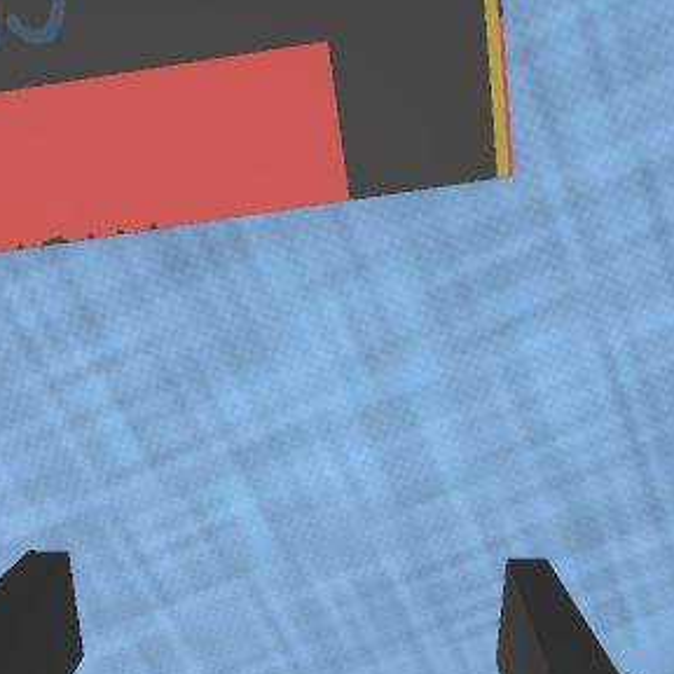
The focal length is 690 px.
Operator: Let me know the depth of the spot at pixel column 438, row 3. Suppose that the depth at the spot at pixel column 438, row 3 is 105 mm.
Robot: 105 mm
